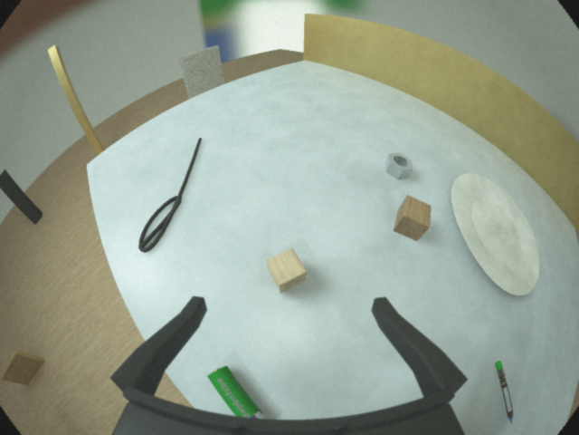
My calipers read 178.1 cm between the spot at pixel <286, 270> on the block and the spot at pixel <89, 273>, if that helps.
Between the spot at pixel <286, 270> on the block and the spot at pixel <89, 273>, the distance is 178.1 cm.
